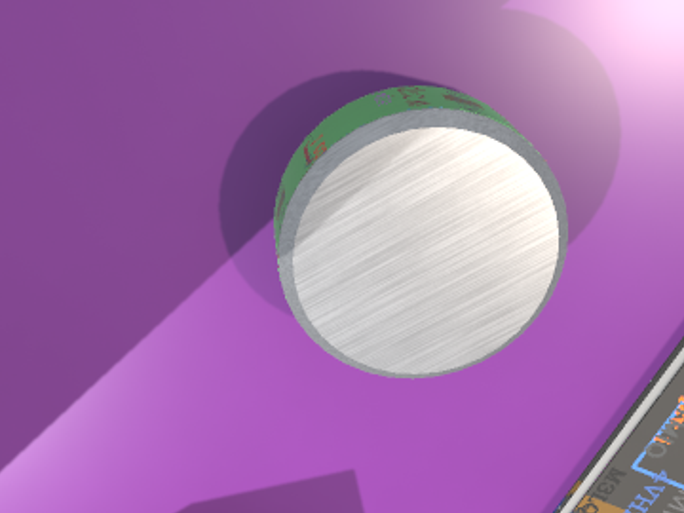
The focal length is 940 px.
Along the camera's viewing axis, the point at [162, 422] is 324 millimeters out.
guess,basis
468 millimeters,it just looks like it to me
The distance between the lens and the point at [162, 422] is 324 millimeters.
